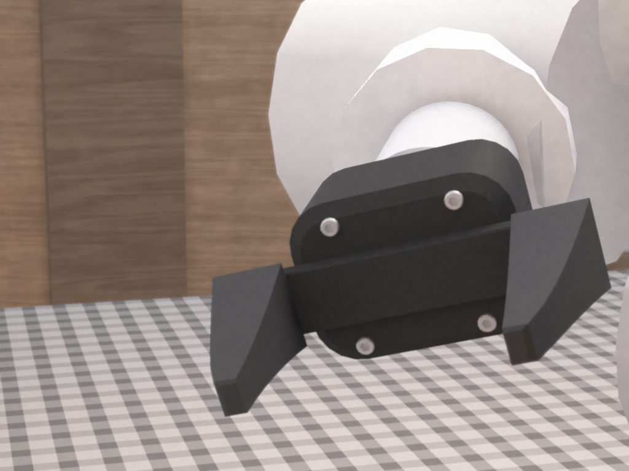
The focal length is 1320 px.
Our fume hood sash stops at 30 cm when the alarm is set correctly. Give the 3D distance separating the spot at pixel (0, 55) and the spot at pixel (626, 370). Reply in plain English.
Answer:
The distance is about 282 cm.
